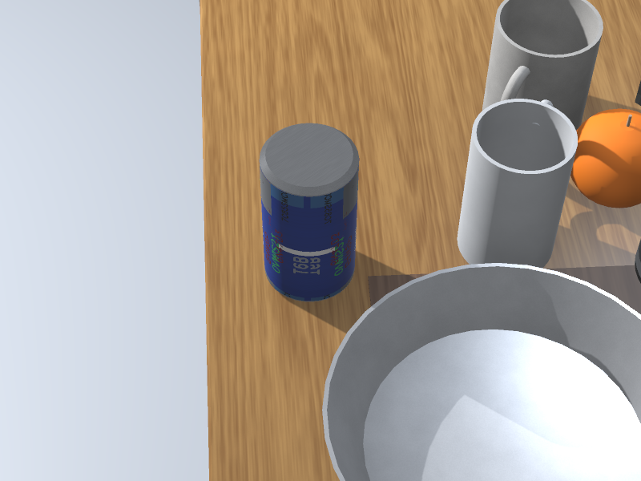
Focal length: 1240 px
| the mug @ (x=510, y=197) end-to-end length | 11.7 cm. |
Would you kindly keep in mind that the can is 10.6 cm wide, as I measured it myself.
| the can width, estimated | 10.6 cm. |
